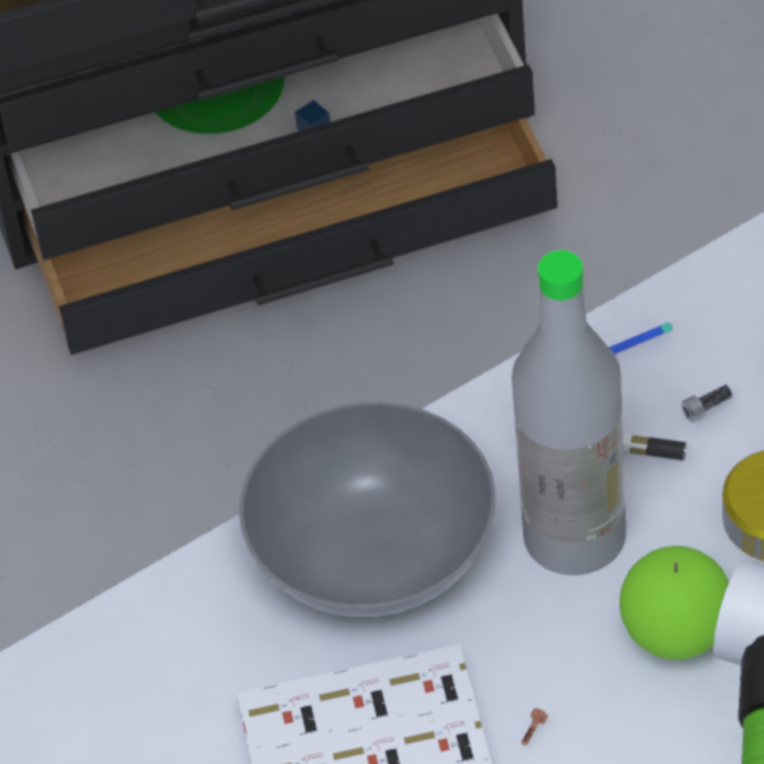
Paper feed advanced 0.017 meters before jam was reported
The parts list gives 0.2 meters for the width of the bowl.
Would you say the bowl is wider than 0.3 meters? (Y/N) N
